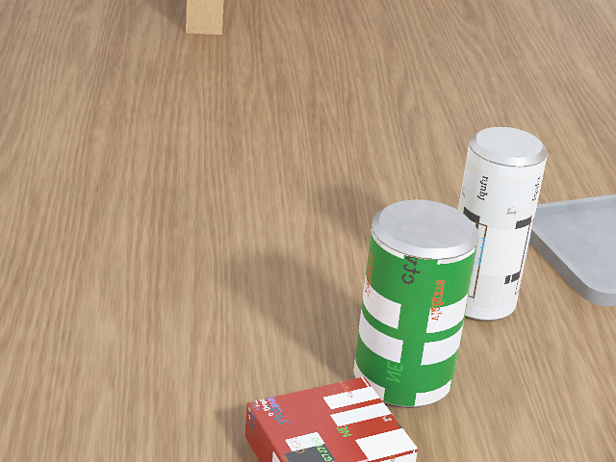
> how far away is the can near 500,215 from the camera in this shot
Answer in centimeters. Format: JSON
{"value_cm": 82.4}
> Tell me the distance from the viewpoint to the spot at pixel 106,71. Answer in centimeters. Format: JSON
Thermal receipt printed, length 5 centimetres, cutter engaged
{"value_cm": 118.6}
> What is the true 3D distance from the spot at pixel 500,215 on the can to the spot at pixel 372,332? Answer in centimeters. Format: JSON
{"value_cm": 13.1}
